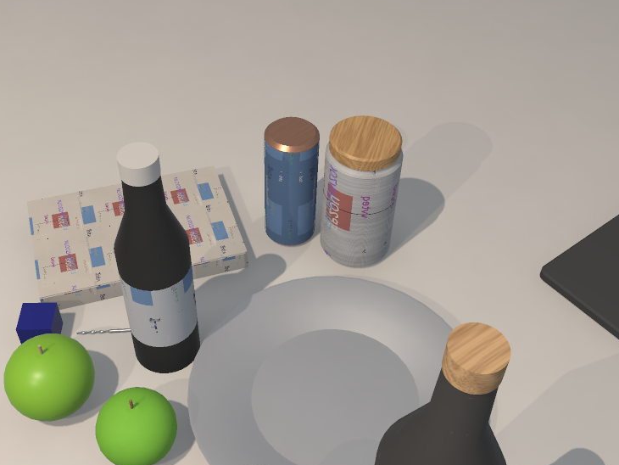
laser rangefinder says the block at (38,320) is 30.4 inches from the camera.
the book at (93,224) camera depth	34.6 inches
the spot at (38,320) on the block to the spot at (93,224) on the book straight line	5.7 inches
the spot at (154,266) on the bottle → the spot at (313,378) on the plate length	8 inches
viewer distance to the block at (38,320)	30.4 inches
